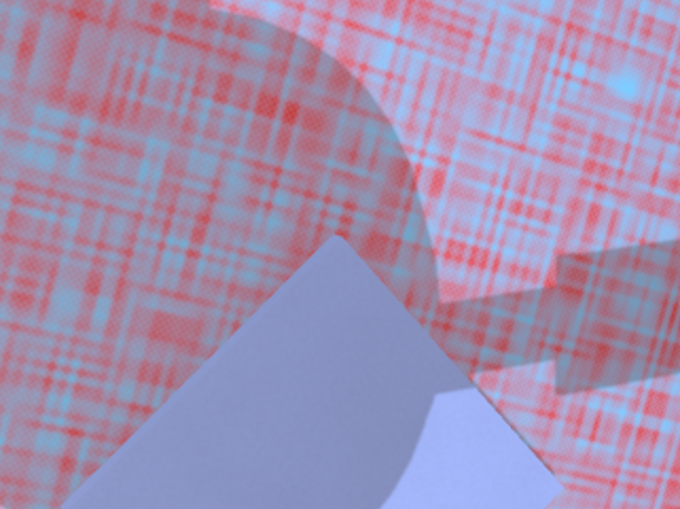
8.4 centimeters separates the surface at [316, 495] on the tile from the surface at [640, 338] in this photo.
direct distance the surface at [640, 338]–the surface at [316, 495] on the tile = 8.4 centimeters
